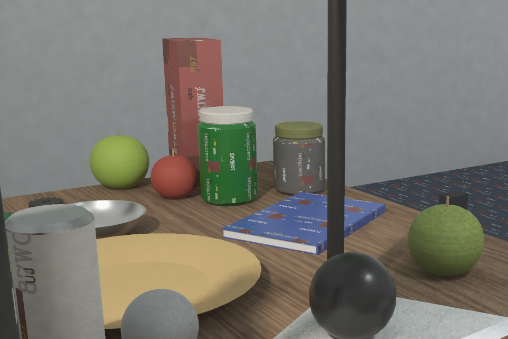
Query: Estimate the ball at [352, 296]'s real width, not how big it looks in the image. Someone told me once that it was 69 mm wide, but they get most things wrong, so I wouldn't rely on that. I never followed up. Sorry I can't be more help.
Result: 64 mm
